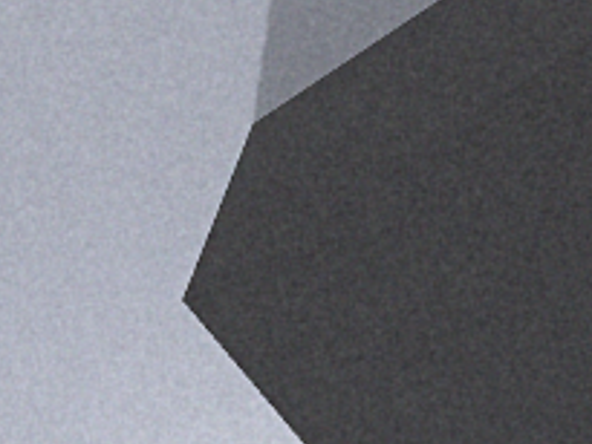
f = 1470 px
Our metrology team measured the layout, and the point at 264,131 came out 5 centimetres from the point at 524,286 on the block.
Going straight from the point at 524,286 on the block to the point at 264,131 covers 5 centimetres.
